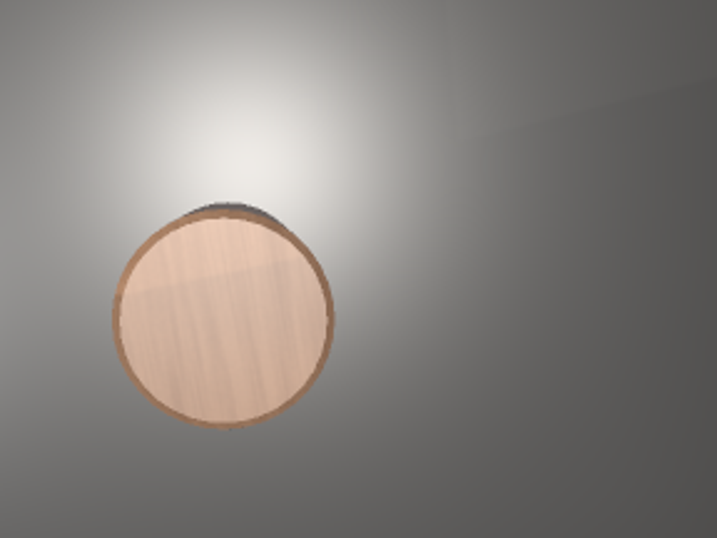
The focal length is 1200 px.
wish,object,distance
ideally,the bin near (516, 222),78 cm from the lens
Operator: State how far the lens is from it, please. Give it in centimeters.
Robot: Roughly 23 centimeters
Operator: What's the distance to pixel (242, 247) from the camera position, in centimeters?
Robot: Roughly 15.8 centimeters
